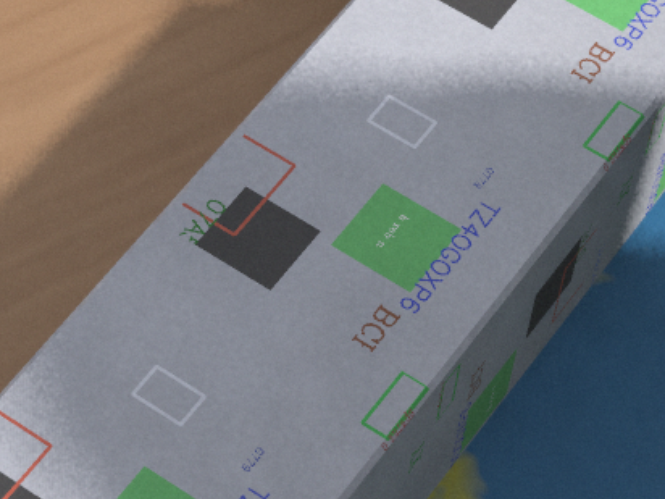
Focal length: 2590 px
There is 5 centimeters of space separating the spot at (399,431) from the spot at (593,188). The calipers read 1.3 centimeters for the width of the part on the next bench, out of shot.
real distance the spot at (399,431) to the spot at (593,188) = 5 centimeters
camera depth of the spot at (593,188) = 37 centimeters
